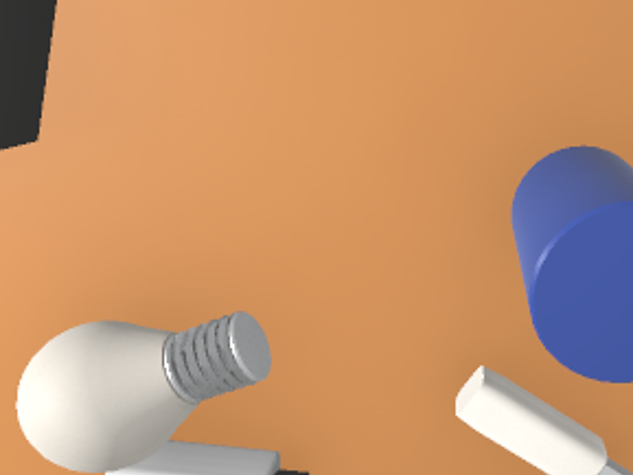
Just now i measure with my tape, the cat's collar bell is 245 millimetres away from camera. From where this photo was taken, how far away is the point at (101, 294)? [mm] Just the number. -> 180
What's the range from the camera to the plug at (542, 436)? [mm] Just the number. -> 153
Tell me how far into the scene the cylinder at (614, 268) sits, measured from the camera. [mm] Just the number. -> 97
